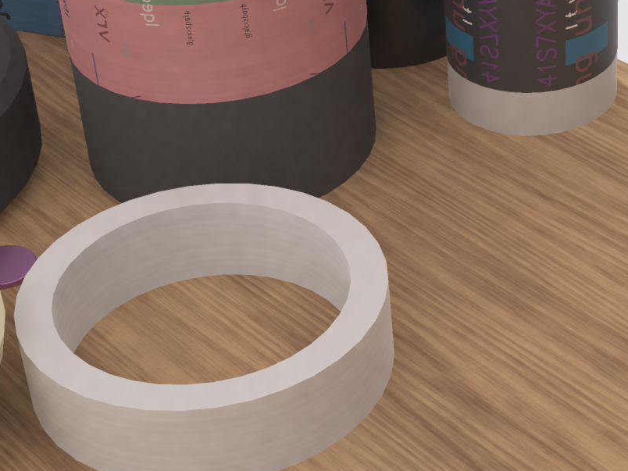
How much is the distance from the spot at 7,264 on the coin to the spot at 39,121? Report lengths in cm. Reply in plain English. Approximately 6.9 cm.
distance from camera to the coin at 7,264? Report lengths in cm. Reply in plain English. It's about 53.5 cm away.
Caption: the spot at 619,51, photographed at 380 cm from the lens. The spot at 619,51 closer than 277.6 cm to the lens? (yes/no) No
